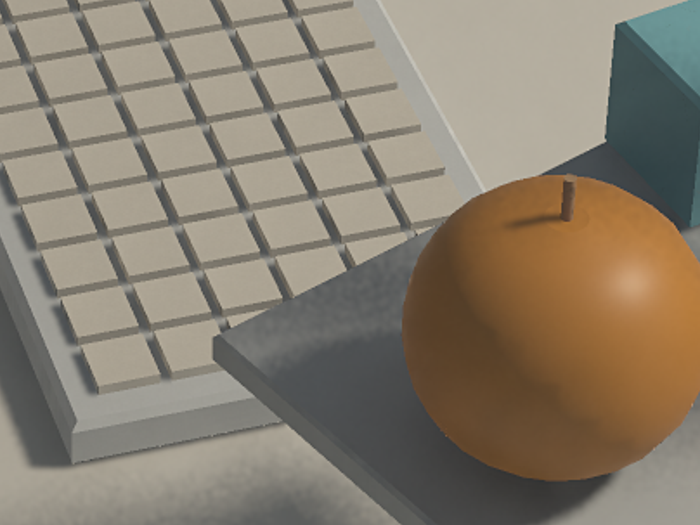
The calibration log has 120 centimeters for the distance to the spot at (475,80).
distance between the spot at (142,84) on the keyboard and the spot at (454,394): 33 centimeters
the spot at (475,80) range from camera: 120 centimeters
